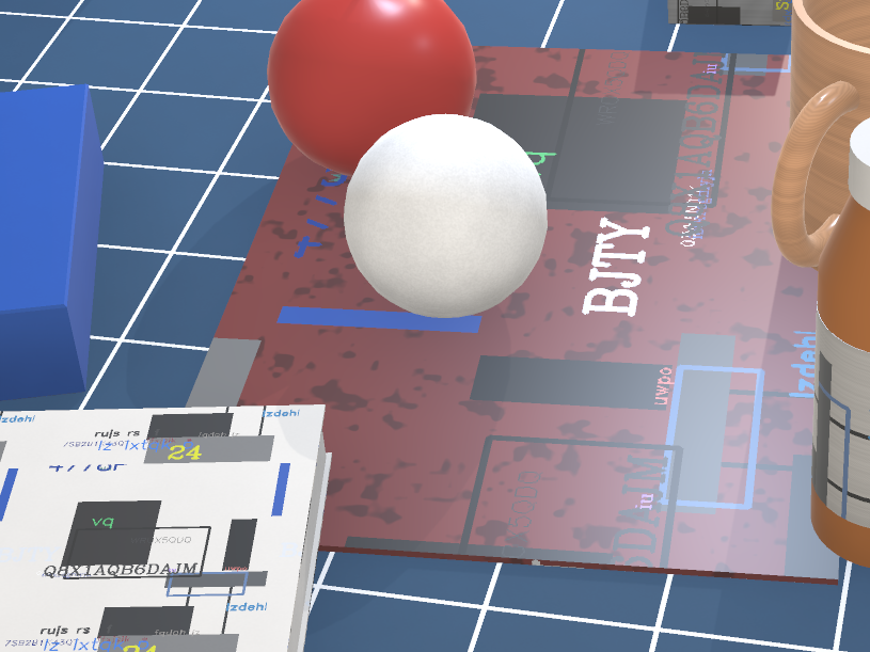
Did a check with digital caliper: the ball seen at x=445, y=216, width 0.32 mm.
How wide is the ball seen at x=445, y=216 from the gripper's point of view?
0.32 mm can't be right. It looks like about 63 mm.
